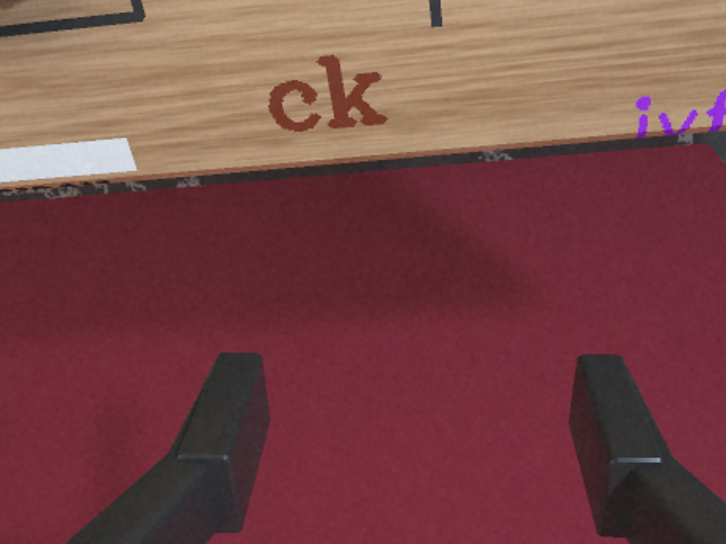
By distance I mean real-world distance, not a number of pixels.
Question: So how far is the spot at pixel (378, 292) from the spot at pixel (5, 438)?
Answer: 327 millimeters

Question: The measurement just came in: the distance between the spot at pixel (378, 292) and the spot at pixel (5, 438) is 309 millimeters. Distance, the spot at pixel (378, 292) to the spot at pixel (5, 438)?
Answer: 309 millimeters

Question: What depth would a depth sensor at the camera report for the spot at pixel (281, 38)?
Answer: 116 millimeters

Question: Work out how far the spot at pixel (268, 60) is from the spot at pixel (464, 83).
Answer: 33 millimeters

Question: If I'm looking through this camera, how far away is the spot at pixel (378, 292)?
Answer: 633 millimeters

